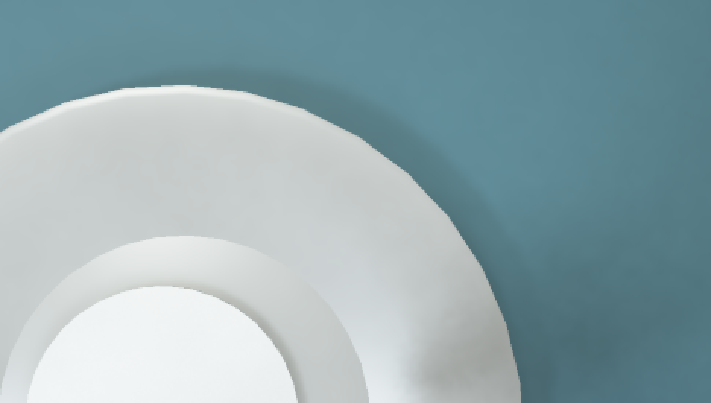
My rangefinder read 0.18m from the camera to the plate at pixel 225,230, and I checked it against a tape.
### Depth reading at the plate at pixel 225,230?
0.18m

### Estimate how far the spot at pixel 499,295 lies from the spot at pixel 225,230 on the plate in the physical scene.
0.072m

